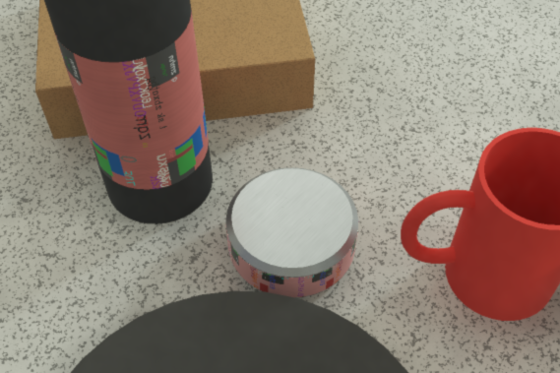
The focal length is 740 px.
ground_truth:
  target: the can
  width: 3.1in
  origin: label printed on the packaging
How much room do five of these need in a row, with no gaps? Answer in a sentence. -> It works out to 15.5in.
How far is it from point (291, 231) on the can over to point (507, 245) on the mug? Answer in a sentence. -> I get 4.9in.
